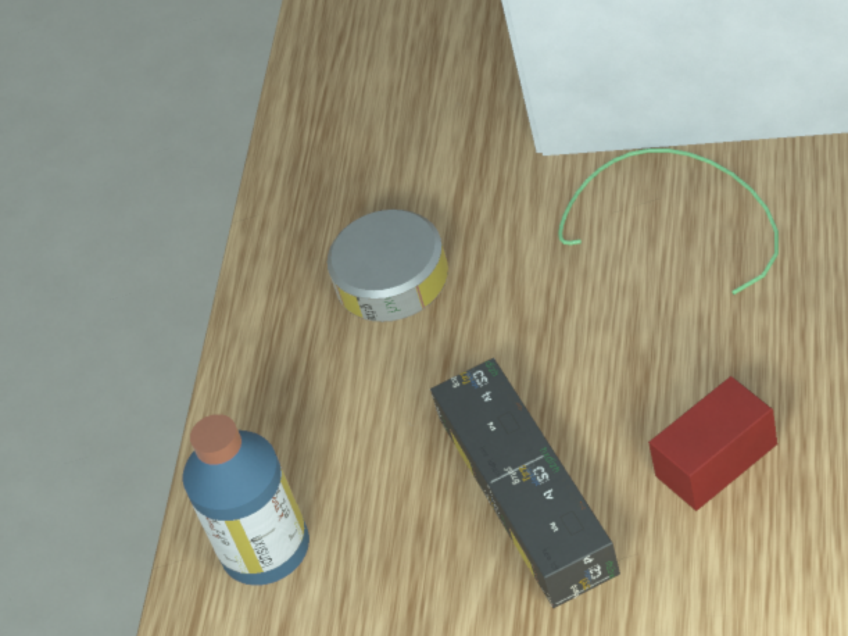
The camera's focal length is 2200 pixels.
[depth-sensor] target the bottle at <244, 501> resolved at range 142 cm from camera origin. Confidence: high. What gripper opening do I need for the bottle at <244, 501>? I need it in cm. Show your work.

Depth ≈ 142.0 cm (given)
Endpoints: (198, 518), (285, 478)
Span in the image = sqrt((285 - 198)^2 + (518 - 478)^2) = 96 px
Real span = depth * span in the image / focal length = 142.0 * 96 / 2200 = 6.2 cm
